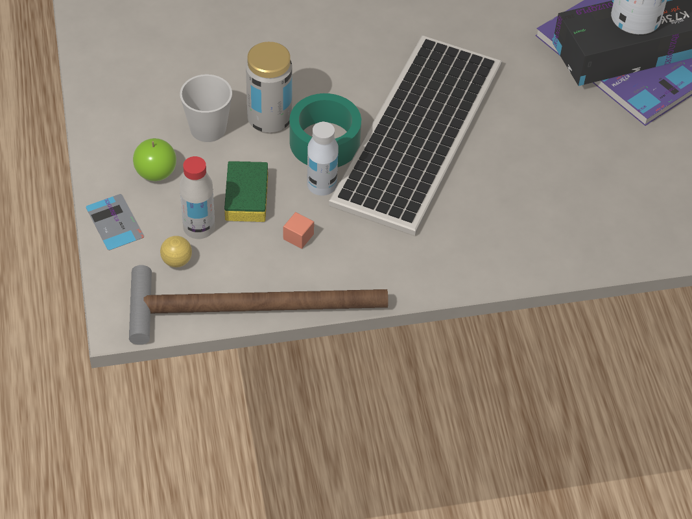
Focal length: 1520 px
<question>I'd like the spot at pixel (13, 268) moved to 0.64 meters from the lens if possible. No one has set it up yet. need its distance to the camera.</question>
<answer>roughly 3.12 meters</answer>
